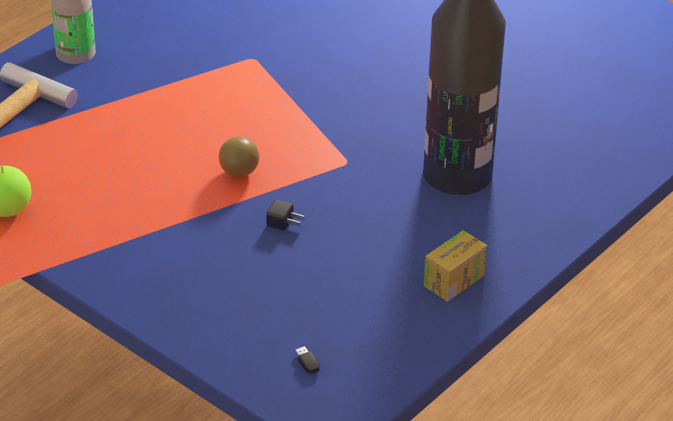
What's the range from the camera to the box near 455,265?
2.22 m
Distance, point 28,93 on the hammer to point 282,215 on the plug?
0.41 m
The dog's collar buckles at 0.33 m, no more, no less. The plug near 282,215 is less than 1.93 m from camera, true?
no
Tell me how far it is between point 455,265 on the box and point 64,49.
0.68 m
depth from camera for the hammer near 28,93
2.51 m
